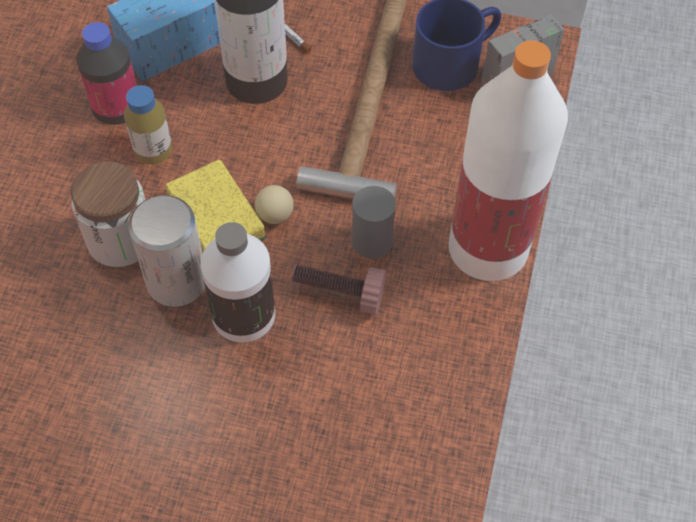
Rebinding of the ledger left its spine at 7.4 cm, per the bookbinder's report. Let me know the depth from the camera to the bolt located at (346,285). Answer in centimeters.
111.2 cm
